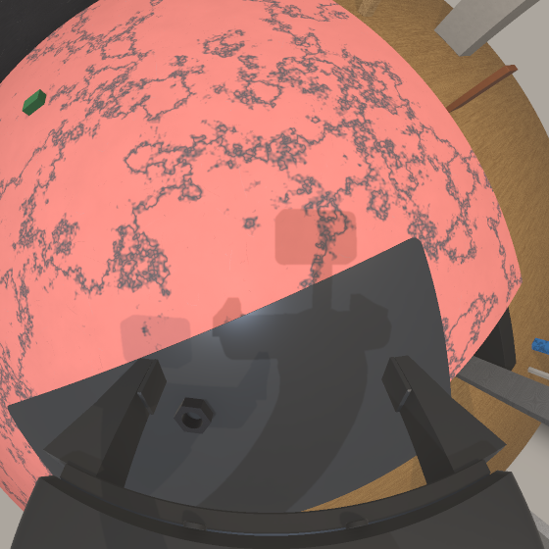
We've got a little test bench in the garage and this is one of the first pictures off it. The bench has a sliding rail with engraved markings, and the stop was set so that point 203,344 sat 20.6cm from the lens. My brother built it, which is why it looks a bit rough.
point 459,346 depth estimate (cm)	24.1
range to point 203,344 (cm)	20.6
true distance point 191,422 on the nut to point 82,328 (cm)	14.9
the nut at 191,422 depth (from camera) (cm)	20
